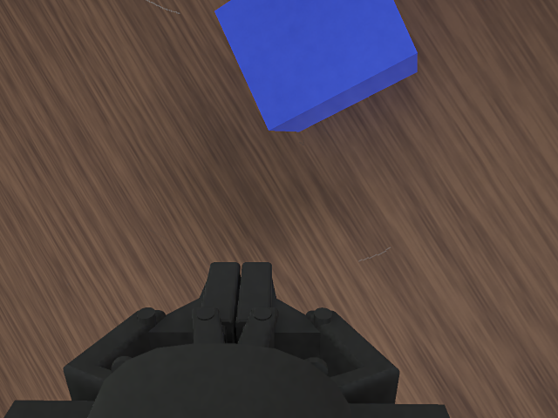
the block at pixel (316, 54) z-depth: 0.139 m
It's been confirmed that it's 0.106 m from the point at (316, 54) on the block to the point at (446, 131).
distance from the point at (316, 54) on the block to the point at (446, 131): 0.106 m
